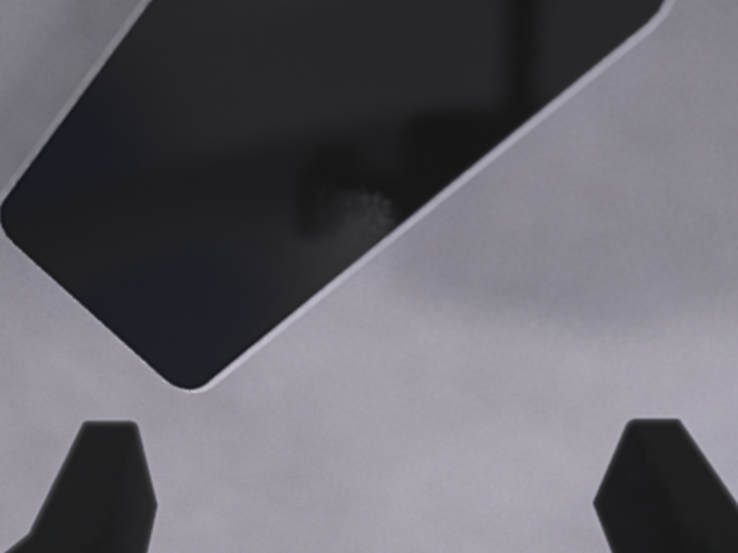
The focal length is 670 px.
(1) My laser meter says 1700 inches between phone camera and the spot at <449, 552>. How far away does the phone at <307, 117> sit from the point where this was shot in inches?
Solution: 5.3 inches
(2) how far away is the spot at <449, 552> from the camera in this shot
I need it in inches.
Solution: 1700 inches can't be right. It looks like about 7.6 inches.
